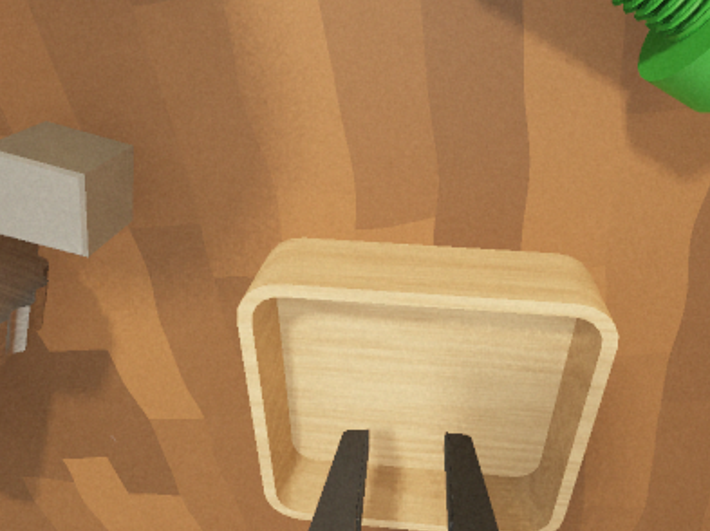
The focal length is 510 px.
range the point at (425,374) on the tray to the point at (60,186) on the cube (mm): 106
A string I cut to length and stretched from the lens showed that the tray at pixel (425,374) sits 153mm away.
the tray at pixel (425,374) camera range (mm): 153
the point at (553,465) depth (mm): 149
